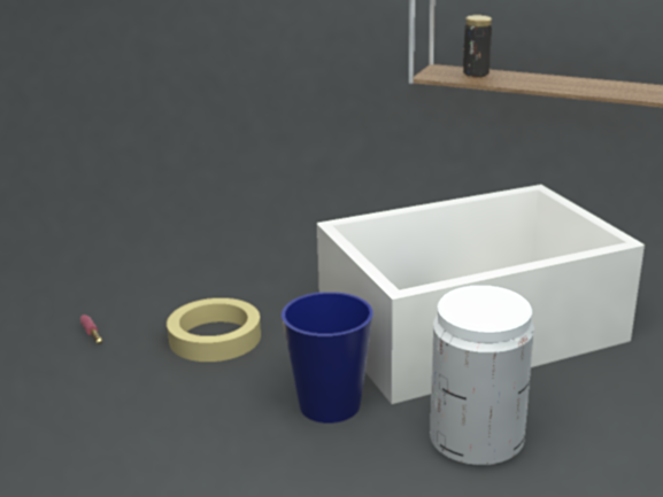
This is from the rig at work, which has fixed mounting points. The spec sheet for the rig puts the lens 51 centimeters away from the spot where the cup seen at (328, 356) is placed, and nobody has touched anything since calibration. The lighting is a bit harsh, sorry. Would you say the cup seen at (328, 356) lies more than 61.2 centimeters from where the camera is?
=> no
